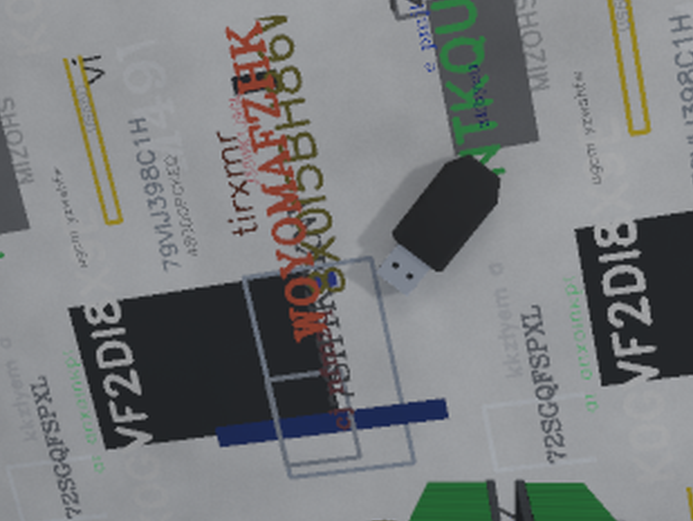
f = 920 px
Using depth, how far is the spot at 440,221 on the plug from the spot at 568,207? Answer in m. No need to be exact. 0.04 m
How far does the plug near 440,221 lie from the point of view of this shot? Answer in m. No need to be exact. 0.26 m
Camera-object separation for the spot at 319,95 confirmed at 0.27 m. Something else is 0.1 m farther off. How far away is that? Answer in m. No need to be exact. 0.37 m
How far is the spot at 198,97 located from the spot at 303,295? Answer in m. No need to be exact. 0.07 m
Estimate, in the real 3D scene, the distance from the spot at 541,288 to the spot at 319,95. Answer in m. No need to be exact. 0.09 m
